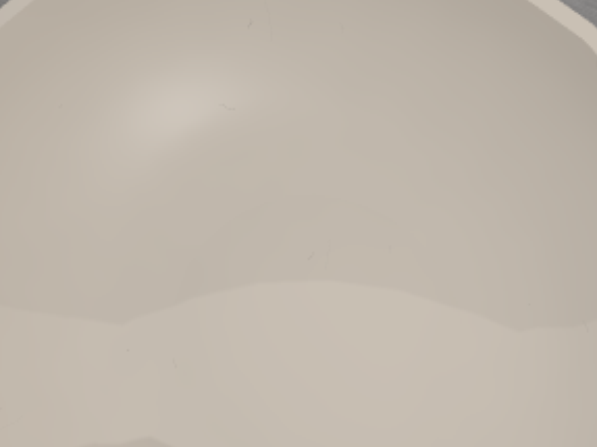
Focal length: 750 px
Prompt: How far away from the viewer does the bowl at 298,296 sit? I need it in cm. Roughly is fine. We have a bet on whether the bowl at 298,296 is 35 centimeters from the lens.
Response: About 19 centimeters from the camera.

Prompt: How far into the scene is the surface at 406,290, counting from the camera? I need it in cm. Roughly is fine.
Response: Somewhere near 18 centimeters.

